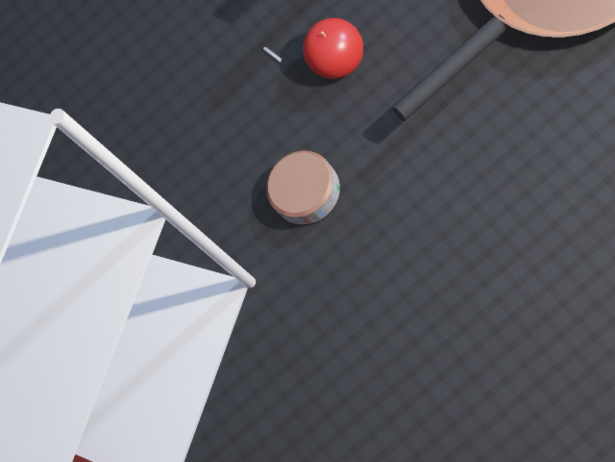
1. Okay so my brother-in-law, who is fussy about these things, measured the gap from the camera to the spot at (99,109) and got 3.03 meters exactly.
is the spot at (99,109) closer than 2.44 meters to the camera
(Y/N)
N
